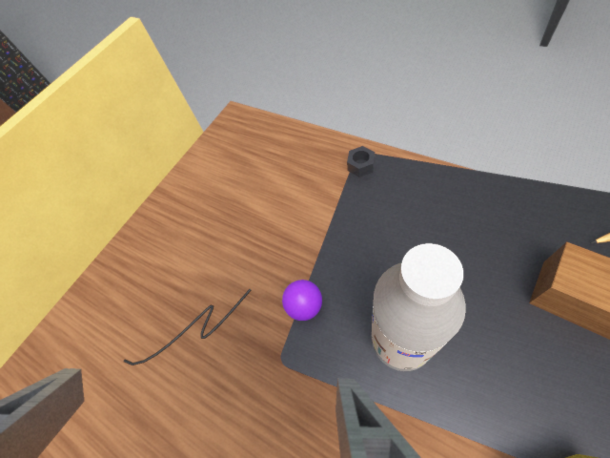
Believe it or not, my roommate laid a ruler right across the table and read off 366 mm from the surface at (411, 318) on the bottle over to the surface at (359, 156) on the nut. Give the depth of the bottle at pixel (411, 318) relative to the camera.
approximately 253 mm
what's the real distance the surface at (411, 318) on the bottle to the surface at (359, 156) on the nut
366 mm
